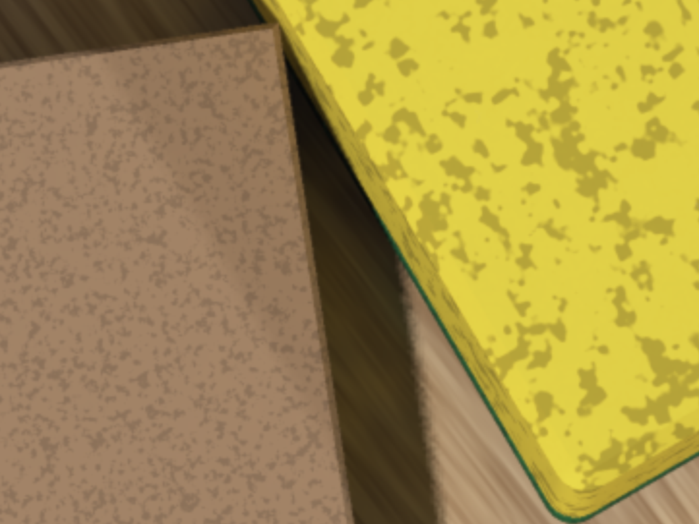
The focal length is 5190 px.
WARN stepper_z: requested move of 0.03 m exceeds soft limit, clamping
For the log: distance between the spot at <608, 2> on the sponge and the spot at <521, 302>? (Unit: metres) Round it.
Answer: 0.04 m
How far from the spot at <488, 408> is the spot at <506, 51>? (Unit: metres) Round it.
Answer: 0.05 m
